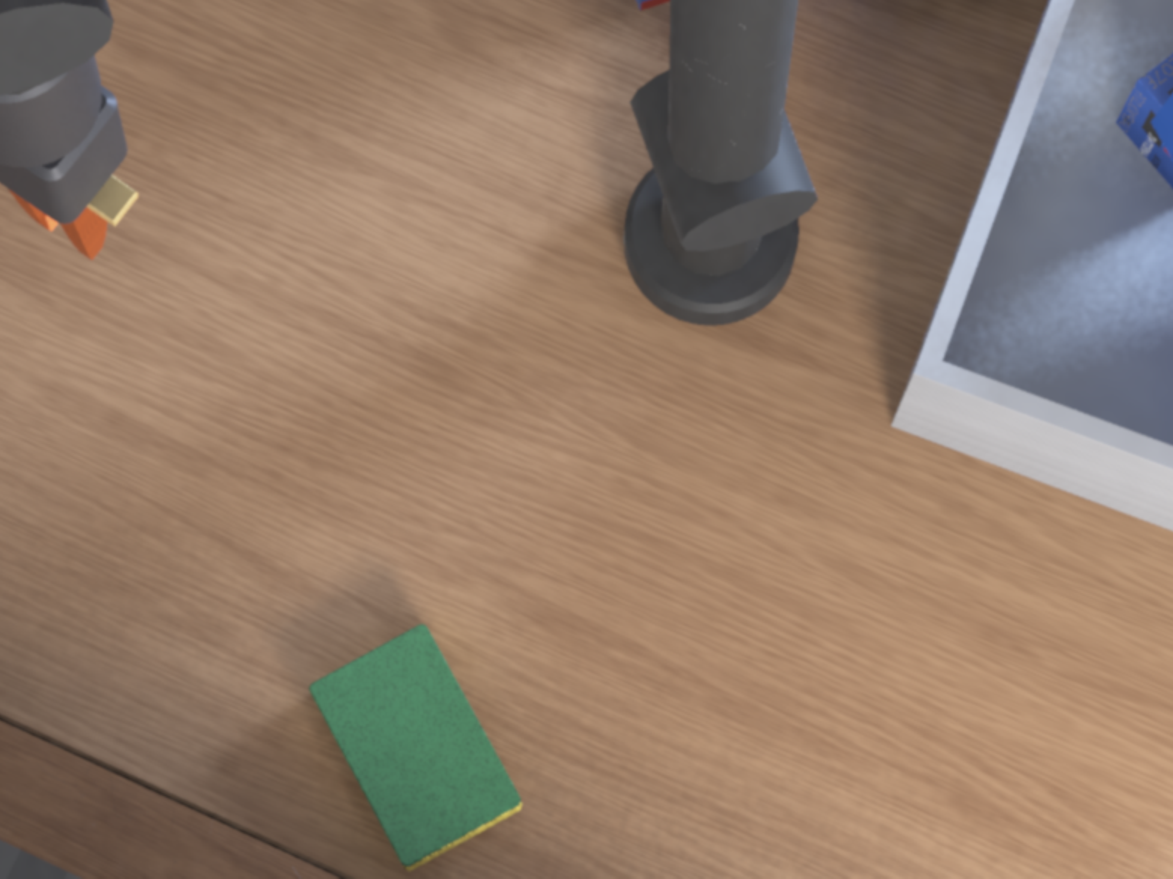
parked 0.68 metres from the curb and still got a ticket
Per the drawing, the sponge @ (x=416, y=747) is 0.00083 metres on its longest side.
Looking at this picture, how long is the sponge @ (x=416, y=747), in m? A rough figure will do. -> About 0.1 metres, going by the photo. Is 0.00083 metres a typo?
